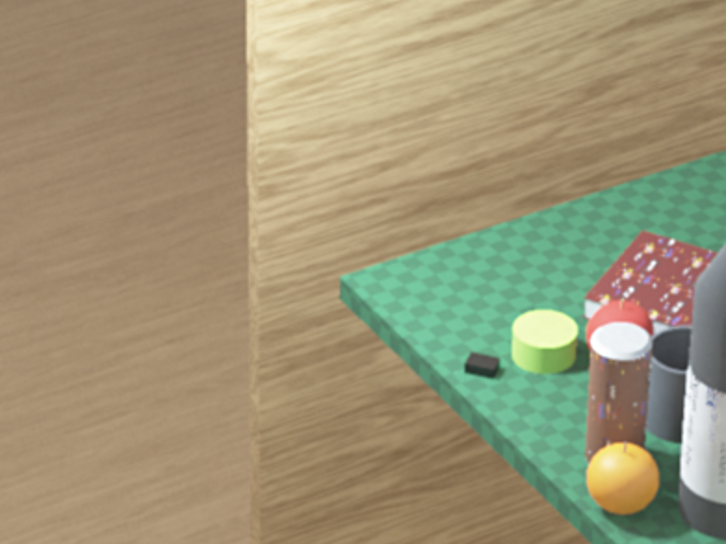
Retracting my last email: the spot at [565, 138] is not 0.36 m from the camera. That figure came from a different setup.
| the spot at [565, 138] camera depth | 3.71 m |
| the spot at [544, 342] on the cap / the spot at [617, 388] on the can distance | 0.18 m |
